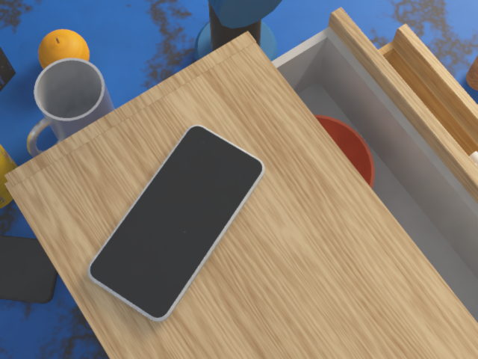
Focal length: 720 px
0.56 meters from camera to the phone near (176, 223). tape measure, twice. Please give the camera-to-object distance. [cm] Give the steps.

Depth: about 56.0 cm (given)
There's nothing to calculate: the depth is 56.0 cm.
